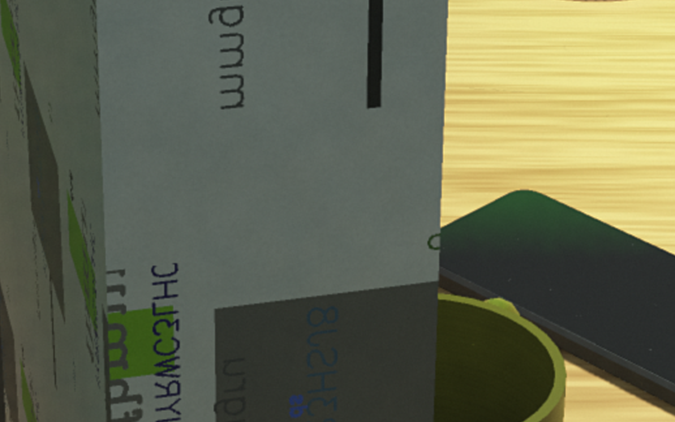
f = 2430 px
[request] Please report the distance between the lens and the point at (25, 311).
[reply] 22.6 inches
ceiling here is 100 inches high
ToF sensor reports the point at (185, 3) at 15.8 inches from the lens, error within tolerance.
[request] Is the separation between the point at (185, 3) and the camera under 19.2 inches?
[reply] yep
